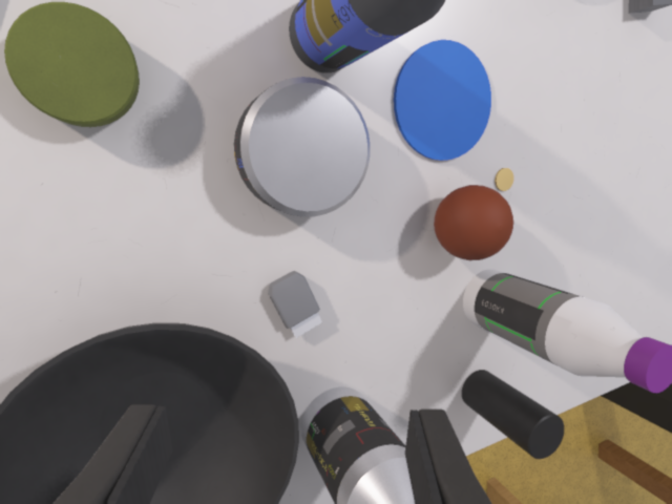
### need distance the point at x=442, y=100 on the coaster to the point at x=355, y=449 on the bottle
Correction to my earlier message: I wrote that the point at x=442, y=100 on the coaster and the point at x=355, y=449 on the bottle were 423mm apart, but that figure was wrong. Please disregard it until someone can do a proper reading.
259mm.

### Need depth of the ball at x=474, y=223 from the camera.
293mm.

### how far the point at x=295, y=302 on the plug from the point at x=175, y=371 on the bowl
92mm.

